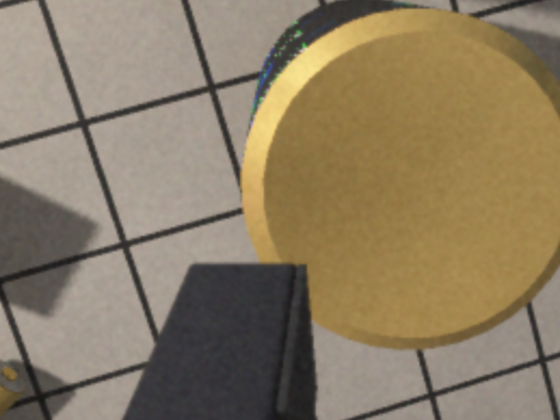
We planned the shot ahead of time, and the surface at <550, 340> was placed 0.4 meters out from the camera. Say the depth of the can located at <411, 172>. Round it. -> 0.22 meters
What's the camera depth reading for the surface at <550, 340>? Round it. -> 0.4 meters
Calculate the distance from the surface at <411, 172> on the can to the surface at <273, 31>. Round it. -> 0.16 meters
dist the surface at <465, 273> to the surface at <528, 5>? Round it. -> 0.18 meters
